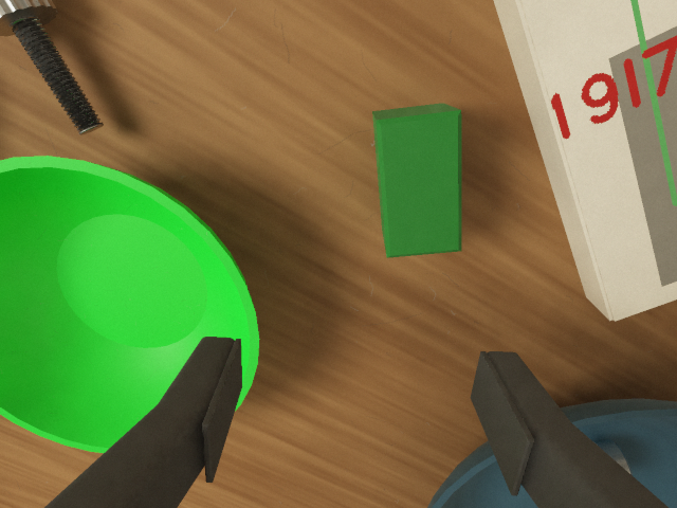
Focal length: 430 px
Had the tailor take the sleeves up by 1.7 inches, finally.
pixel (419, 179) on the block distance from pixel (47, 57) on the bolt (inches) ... 4
